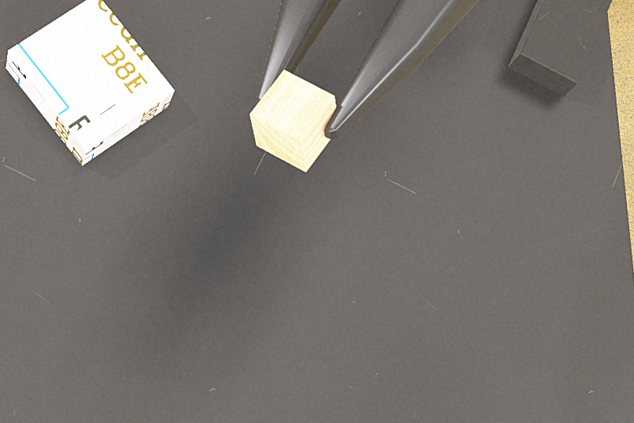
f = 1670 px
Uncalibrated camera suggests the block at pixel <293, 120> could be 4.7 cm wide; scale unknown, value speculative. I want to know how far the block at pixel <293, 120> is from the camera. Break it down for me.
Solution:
Physical size ≈ 3.8 cm
Edges: (260, 101), (329, 139)
Apparent size = √((329 − 260)² + (139 − 101)²) = 79 px
Depth = focal length × physical size / apparent size = 1670 × 3.8 / 79 = 80.3 cm
